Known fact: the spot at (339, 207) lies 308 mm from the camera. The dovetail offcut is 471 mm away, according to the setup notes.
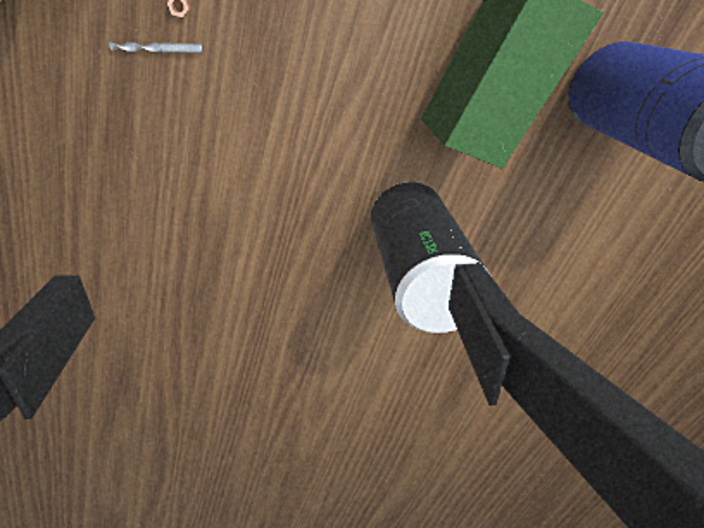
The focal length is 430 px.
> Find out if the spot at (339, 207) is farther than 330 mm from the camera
no
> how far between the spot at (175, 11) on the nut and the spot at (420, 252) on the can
~193 mm
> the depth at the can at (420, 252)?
~232 mm
